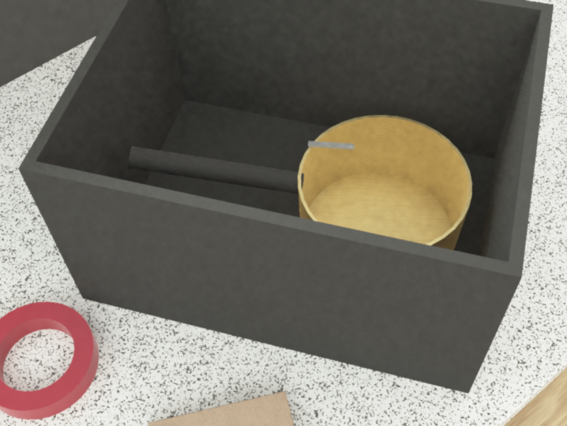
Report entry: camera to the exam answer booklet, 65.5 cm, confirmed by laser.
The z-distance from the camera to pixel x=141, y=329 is 78 cm.
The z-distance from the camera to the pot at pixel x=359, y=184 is 86.9 cm.
